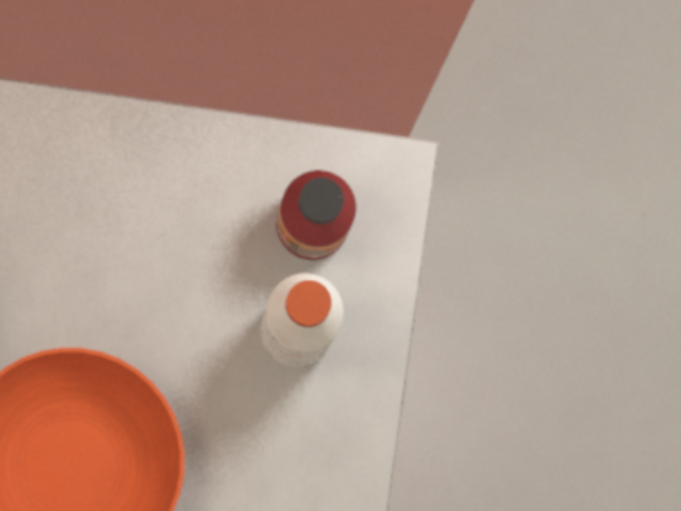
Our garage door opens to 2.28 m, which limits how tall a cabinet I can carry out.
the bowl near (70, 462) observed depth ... 2.38 m
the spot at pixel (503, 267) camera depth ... 3.36 m
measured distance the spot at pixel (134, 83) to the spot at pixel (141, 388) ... 0.61 m
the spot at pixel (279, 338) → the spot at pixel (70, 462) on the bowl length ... 0.19 m
